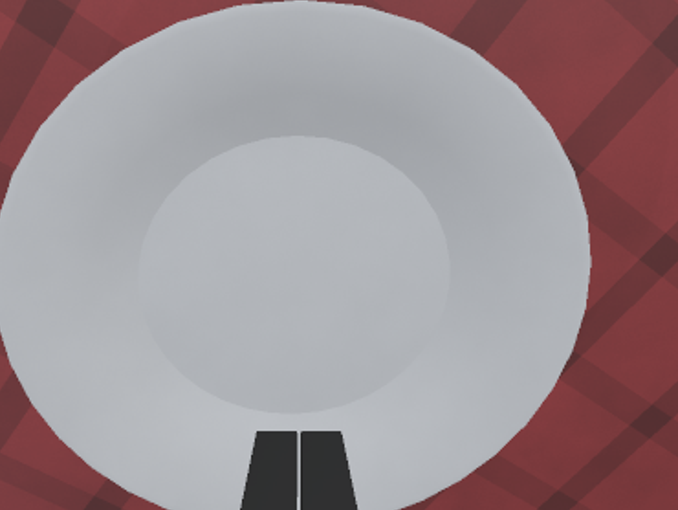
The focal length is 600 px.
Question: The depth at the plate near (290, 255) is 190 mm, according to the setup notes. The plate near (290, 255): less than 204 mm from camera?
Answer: Yes

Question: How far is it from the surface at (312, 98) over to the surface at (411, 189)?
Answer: 43 mm

